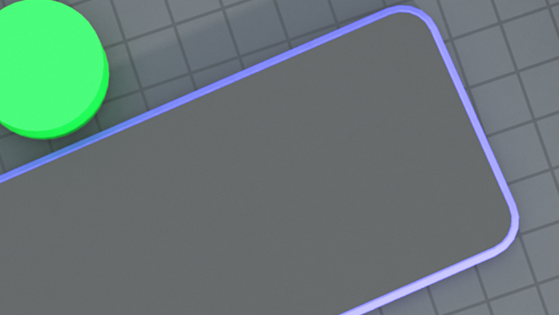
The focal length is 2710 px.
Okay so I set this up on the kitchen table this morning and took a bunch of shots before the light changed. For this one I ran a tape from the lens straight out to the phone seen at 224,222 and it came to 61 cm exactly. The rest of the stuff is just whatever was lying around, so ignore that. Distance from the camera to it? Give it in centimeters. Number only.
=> 61
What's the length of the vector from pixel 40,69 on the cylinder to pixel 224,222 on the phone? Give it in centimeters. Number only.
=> 5
